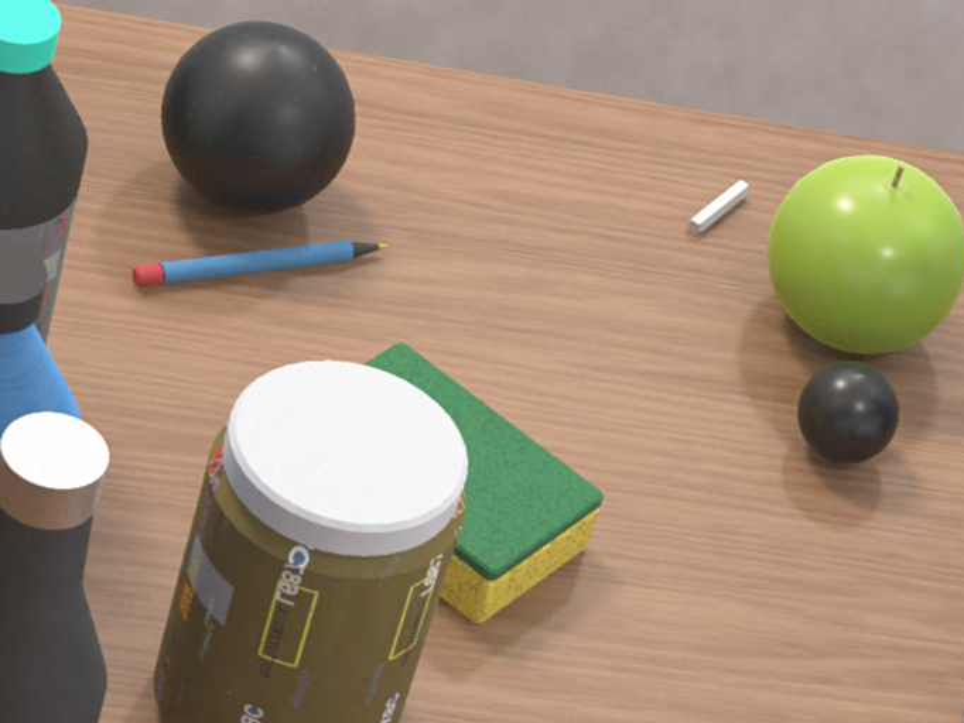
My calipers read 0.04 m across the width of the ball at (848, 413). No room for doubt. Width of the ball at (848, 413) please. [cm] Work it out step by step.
True size = 4.0 cm (as stated)
There's nothing to calculate: the width is 4.0 cm.
